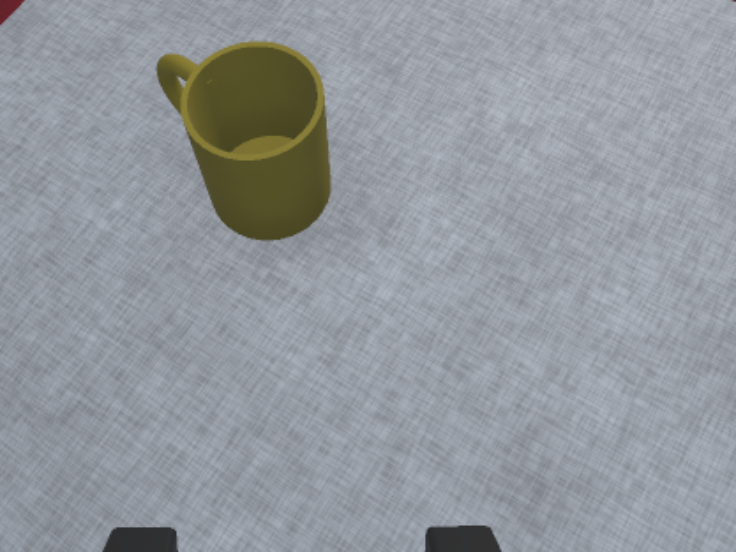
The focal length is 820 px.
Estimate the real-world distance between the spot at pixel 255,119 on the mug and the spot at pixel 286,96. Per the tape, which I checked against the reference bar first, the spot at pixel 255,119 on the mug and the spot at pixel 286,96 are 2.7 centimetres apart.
2.7 centimetres
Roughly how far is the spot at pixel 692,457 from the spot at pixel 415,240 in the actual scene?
about 14.9 centimetres
